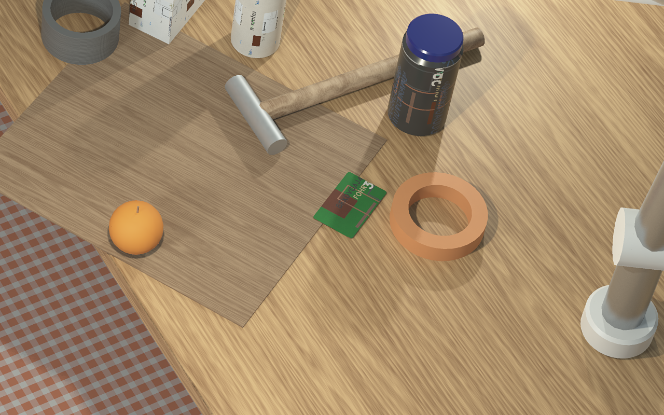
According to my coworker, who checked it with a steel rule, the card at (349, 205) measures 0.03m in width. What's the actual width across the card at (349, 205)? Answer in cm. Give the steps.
Actual span = 3.0 cm (as stated)
So the width is 3.0 cm.
